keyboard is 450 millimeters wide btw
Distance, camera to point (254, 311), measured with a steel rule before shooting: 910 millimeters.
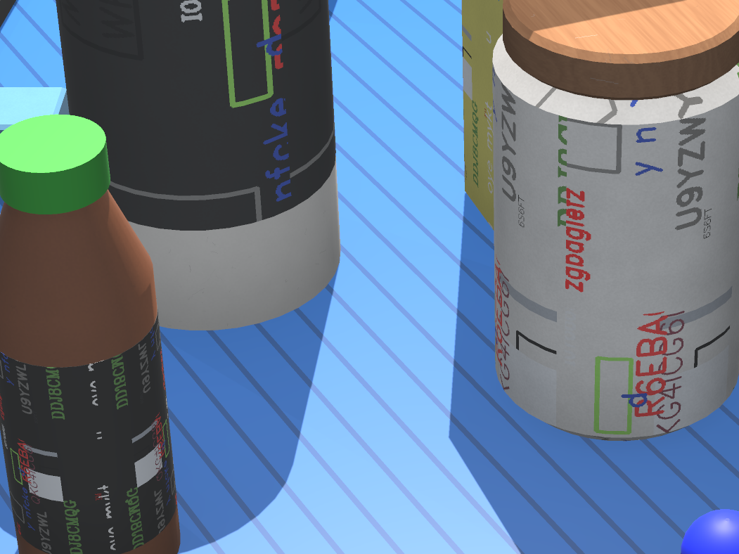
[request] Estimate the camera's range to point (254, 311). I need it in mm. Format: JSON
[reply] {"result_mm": 910}
